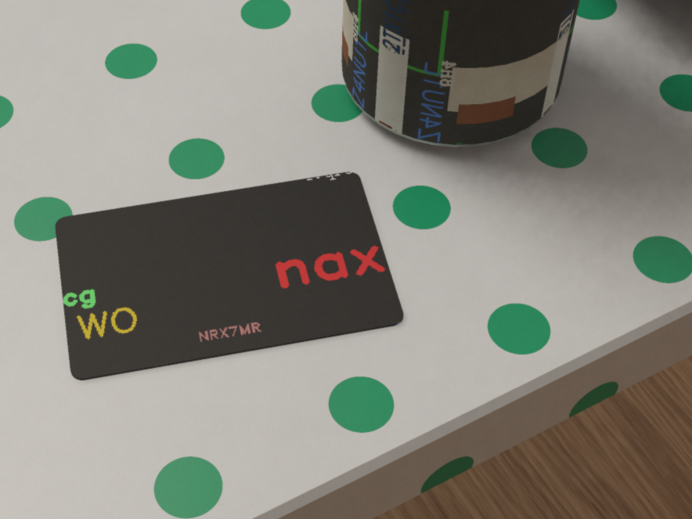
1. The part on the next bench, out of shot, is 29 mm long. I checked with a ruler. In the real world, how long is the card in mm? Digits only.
86
